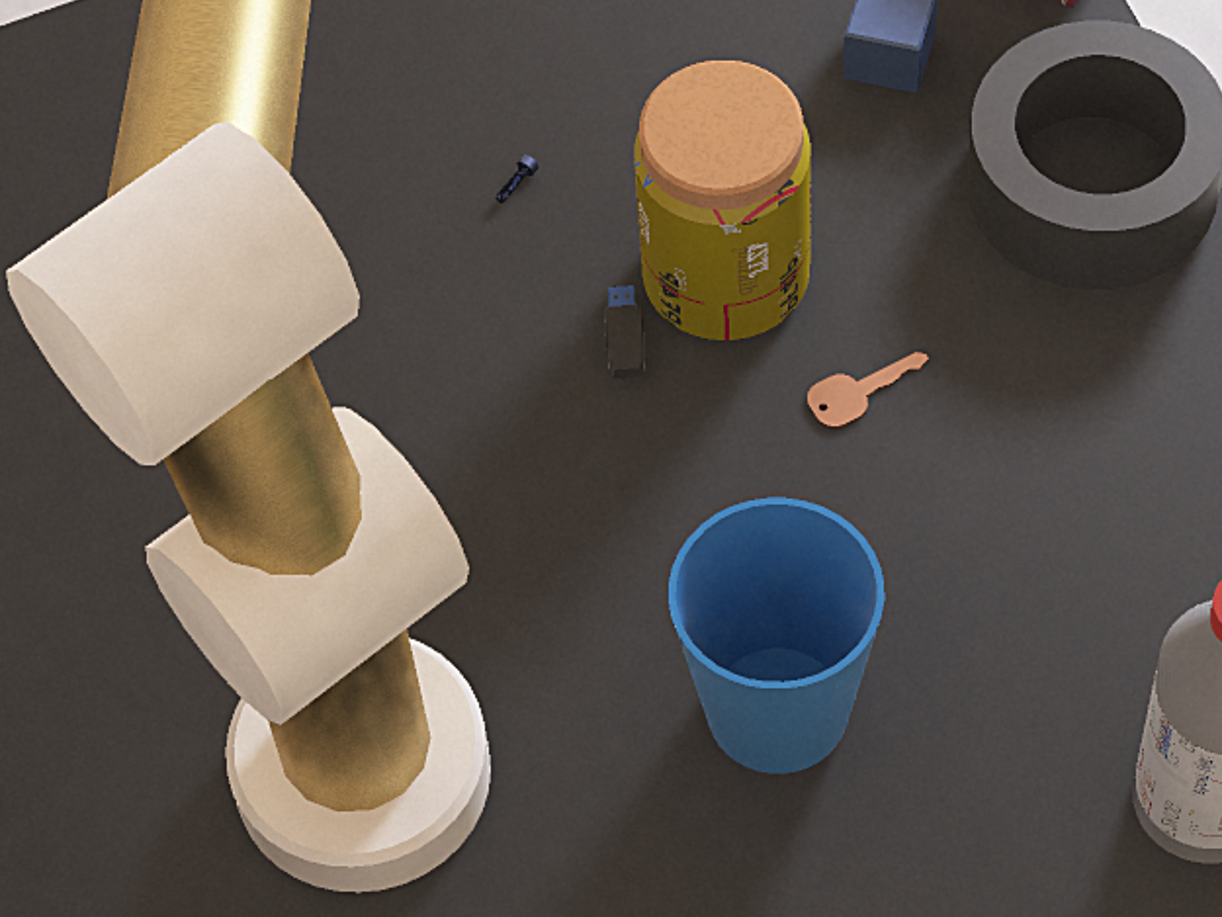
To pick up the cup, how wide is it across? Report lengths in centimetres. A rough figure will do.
8
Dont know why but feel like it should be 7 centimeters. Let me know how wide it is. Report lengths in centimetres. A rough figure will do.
8
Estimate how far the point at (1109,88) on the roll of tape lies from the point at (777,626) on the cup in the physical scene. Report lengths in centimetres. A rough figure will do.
31
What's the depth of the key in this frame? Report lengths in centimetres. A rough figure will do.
156
